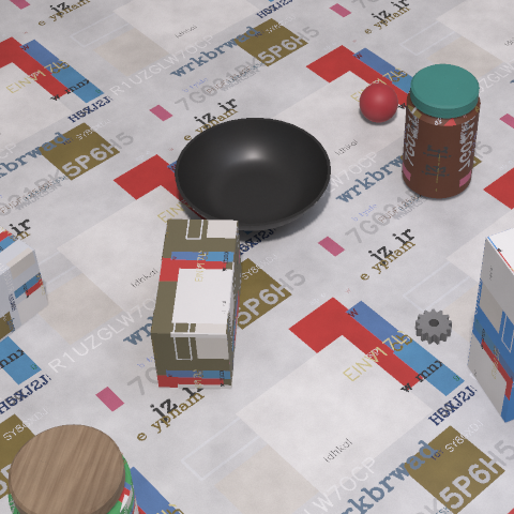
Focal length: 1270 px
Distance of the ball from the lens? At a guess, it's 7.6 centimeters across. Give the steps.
Actual span ≈ 3.9 cm
Edges: (359, 102), (397, 102)
Apparent span = 397 − 359 = 38 px
Distance from the camera = focal length × actual span / apparent span = 1270 × 3.9 / 38 = 130.3 cm
